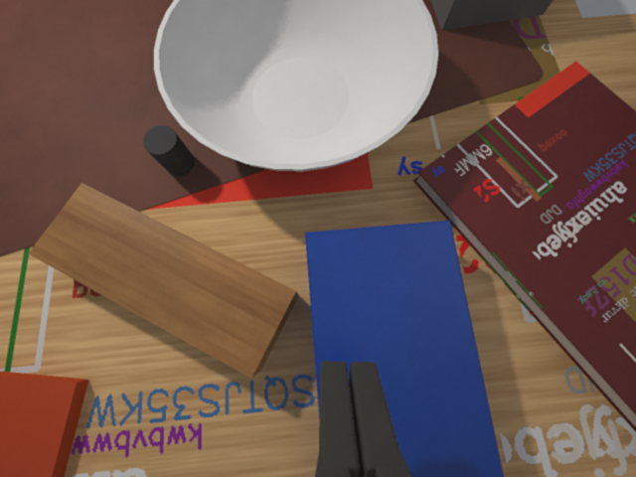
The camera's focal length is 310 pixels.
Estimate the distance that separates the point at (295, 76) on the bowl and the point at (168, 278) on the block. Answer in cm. ~17 centimetres
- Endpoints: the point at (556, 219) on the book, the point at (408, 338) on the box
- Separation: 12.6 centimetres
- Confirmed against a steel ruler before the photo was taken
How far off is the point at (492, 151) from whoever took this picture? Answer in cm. The depth is 20.6 centimetres.
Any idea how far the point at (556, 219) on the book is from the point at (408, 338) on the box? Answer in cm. 12.6 centimetres
